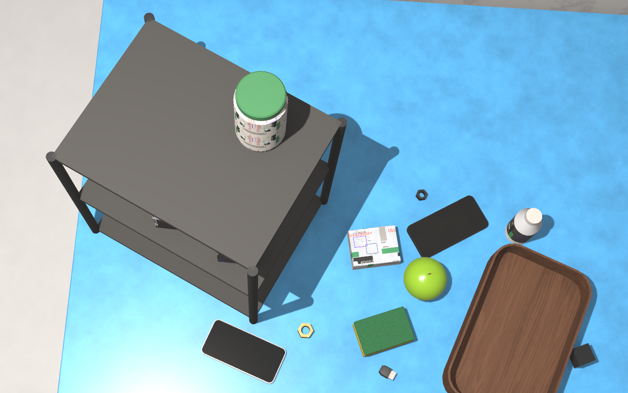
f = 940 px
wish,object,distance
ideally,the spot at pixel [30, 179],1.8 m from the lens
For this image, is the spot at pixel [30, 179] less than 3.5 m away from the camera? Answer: Yes.
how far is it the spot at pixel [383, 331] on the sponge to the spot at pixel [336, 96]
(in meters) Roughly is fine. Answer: 0.5 m.
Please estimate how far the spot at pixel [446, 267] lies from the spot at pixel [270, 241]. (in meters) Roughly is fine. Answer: 0.5 m.
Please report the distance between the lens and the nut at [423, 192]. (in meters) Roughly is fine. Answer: 1.8 m.
